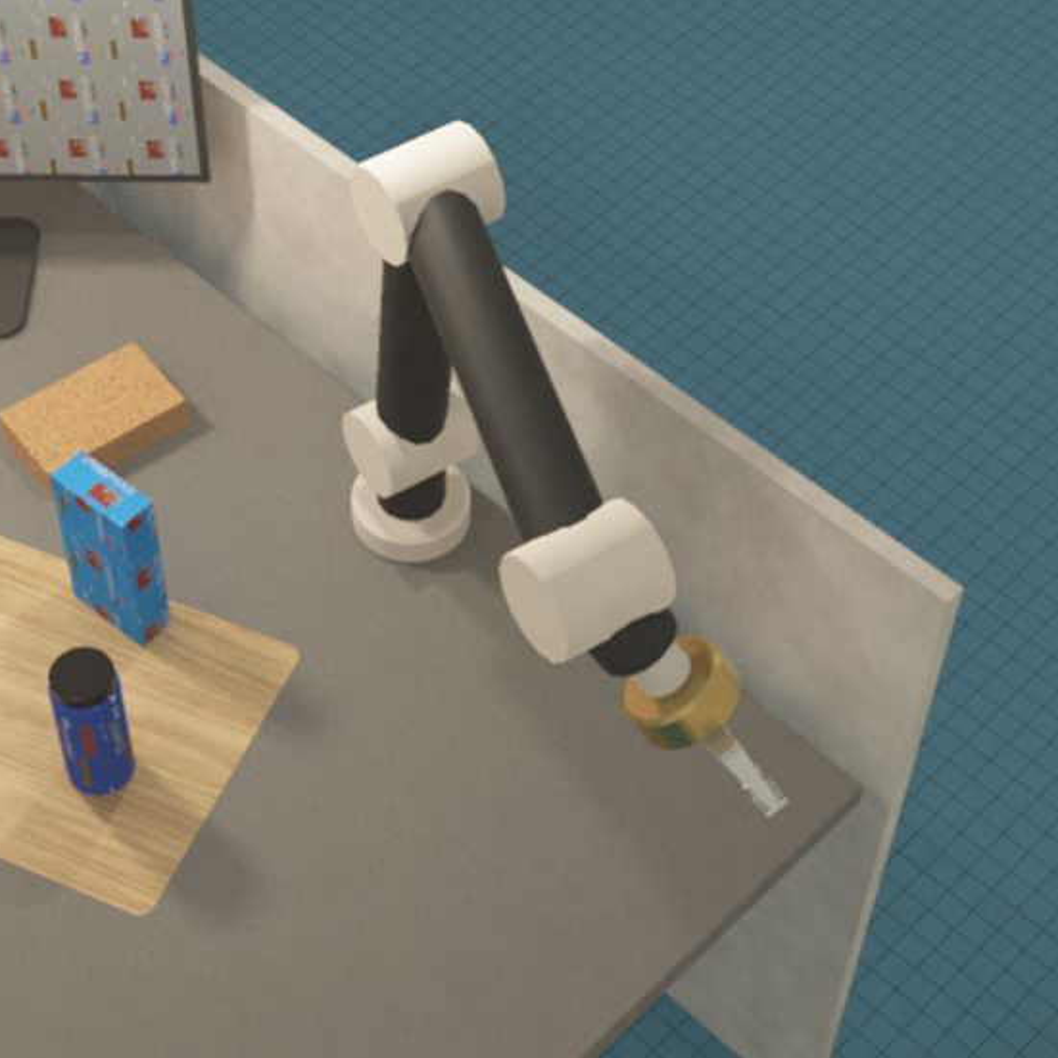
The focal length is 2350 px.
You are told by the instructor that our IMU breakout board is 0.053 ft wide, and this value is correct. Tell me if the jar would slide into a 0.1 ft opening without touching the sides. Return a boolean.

false

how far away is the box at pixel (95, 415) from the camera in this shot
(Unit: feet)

7.5 ft

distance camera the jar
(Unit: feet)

6.4 ft

